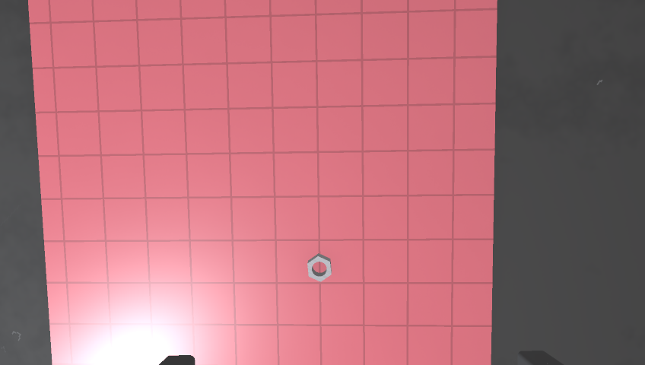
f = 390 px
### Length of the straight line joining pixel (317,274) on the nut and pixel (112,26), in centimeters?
18.2

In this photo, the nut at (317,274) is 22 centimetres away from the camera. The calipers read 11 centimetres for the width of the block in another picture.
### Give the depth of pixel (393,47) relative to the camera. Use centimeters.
21.4

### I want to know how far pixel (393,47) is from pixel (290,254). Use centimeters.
13

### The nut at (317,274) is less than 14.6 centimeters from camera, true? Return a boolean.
False

